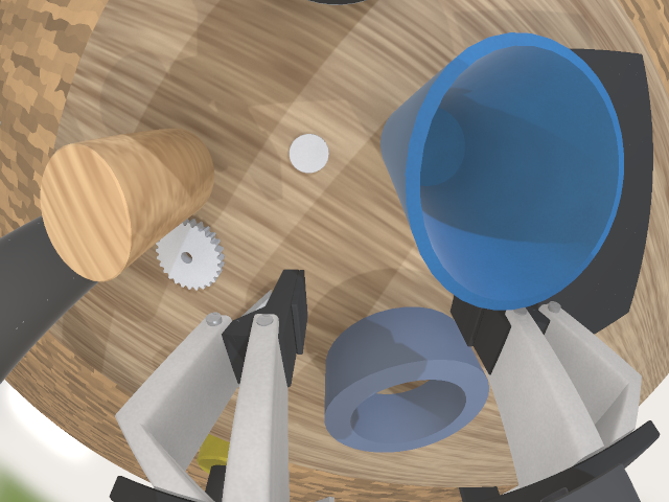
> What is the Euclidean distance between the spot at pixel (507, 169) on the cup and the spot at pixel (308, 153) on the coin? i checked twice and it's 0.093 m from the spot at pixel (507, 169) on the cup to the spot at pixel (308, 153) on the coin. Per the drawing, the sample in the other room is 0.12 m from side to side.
0.093 m
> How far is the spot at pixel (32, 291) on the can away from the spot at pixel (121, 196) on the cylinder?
It comes to 0.073 m.
